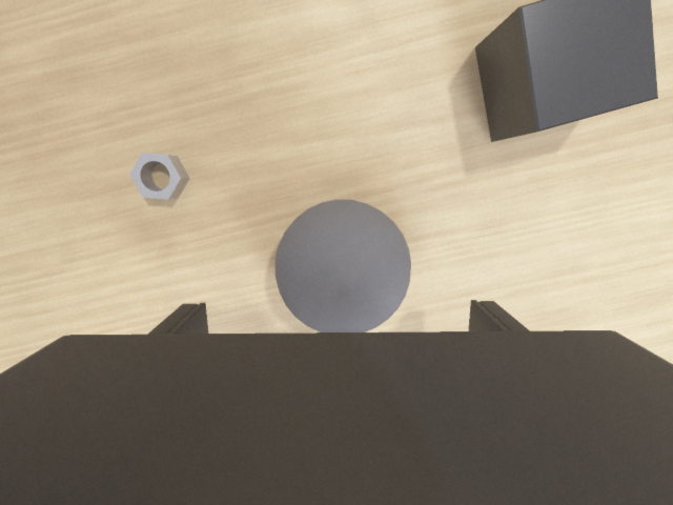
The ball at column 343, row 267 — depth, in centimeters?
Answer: 11.6 centimeters
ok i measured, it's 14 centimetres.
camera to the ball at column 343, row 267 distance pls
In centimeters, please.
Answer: 14 centimeters
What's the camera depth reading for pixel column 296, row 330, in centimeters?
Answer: 21.6 centimeters
